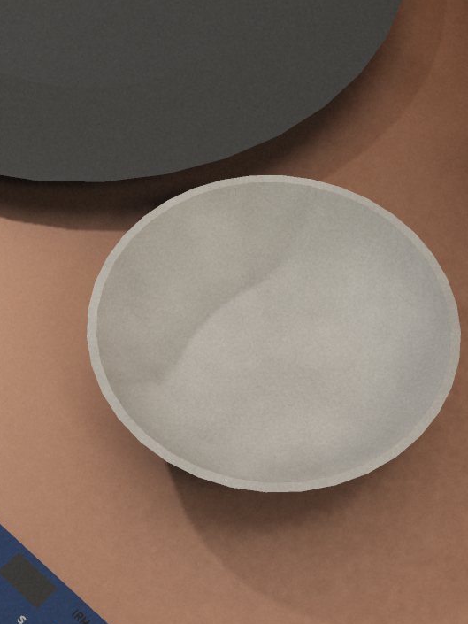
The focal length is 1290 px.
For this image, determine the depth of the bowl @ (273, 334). Approximately 43.5 cm.
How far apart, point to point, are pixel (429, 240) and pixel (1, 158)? That's roughly 15.6 cm.
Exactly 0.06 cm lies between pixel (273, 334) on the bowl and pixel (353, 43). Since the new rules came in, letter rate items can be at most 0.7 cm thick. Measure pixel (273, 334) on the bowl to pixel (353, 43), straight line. 0.06 cm can't be right. It looks like about 13.1 cm.
